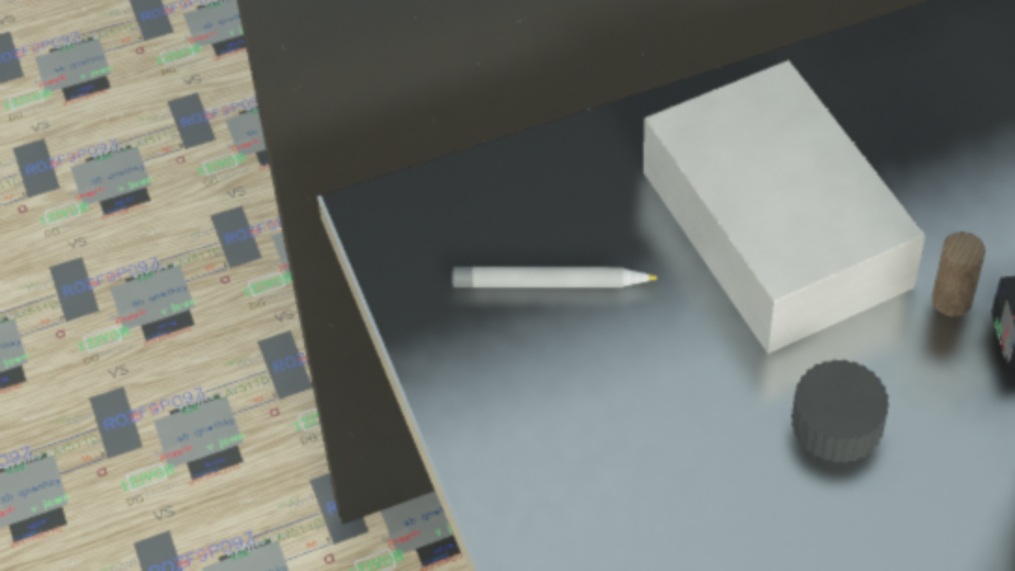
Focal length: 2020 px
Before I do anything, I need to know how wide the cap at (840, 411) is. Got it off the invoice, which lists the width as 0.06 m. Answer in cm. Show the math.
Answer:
Real size ≈ 6.0 cm, as given
Answer: 6.0 cm
